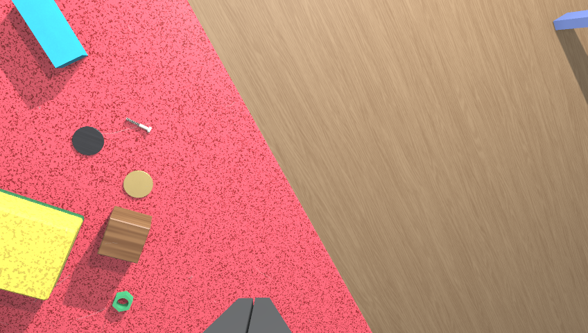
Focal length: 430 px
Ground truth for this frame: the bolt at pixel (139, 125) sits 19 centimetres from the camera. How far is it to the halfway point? 9.5 centimetres
